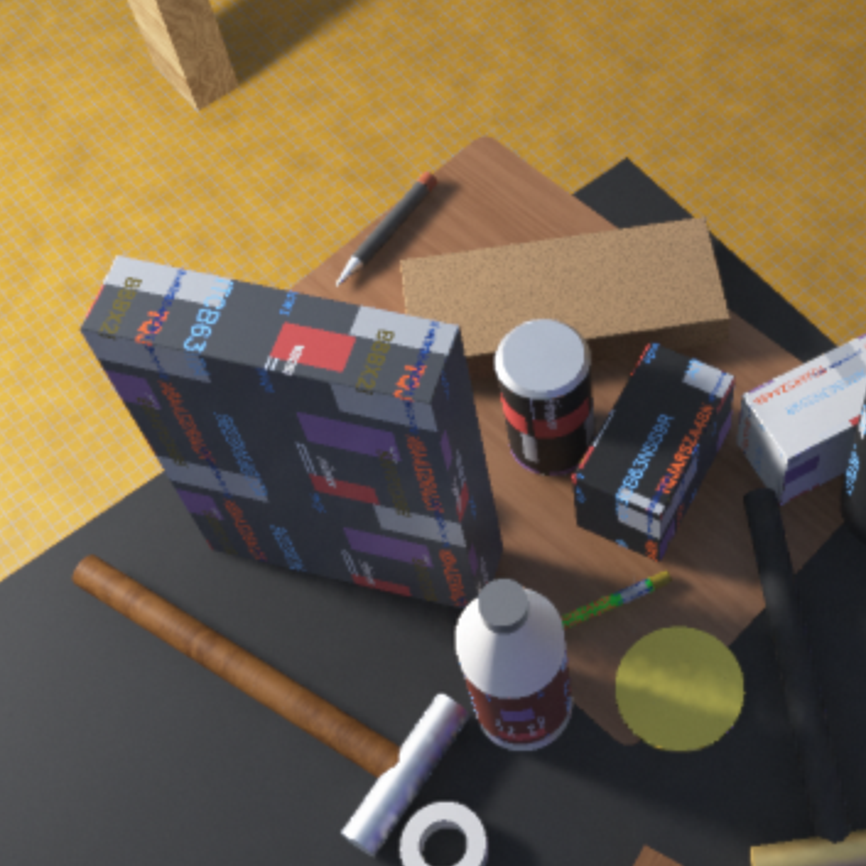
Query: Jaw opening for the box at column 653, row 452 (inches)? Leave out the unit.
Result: 3.2
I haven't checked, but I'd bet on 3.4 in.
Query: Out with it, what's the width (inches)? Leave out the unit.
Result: 3.2
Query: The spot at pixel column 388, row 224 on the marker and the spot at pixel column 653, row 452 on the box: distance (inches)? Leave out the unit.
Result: 13.3
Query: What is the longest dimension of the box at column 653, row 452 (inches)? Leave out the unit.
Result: 5.6
